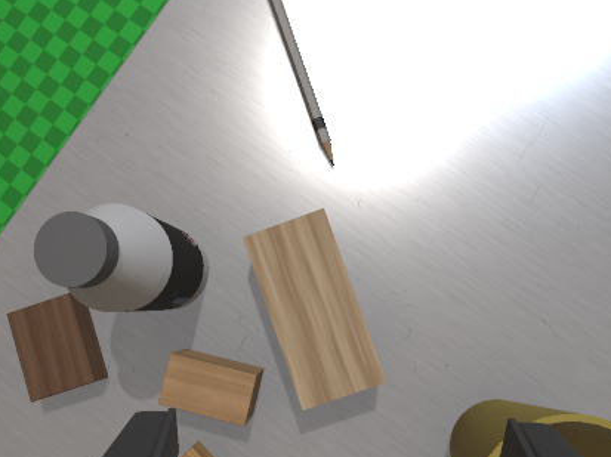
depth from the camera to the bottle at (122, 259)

Approx. 23.6 cm.

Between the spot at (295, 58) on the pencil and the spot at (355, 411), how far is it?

Approx. 21.9 cm.

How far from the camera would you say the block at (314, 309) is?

Approx. 30.1 cm.

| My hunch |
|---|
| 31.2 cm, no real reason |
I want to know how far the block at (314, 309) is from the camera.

Approx. 30.1 cm.

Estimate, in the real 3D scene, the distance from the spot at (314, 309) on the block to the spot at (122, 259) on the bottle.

Approx. 10.9 cm.

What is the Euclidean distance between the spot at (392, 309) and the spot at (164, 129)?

Approx. 18.3 cm.

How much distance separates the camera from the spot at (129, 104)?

Approx. 37 cm.

